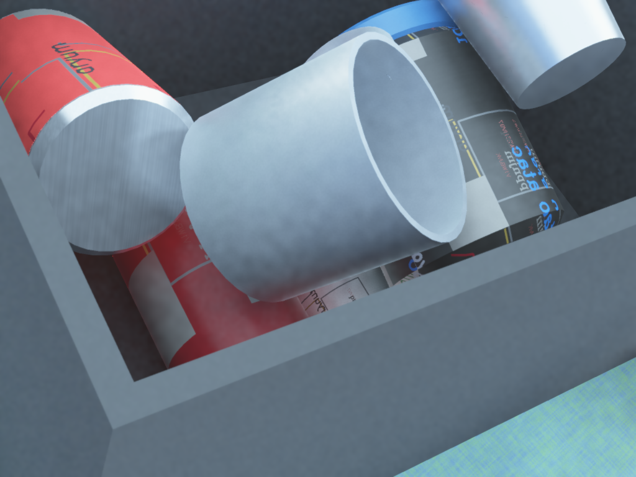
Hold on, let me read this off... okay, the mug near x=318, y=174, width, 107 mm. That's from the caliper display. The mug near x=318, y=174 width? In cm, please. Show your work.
Physical size ≈ 10.7 cm (your figure)
There's nothing to calculate: the width is 10.7 cm.
